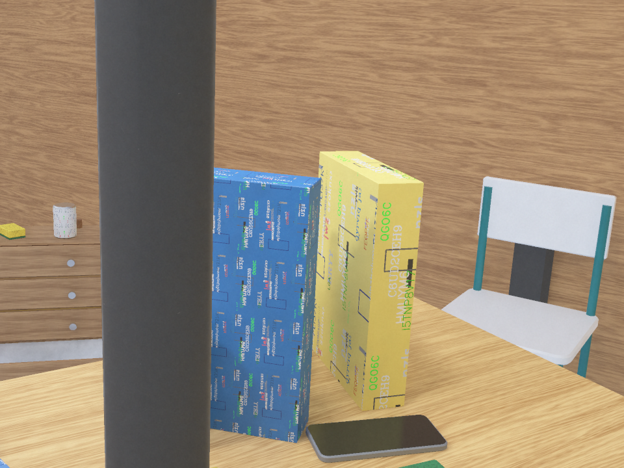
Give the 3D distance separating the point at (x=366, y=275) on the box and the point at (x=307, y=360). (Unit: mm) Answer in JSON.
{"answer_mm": 123}
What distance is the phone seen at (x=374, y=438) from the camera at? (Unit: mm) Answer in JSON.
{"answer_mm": 897}
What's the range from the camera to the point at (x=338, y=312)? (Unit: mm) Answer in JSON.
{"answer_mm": 1034}
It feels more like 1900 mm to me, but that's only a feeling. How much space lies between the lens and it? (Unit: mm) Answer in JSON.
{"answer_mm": 1034}
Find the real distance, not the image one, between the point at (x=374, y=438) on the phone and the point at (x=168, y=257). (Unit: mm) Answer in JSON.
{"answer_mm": 526}
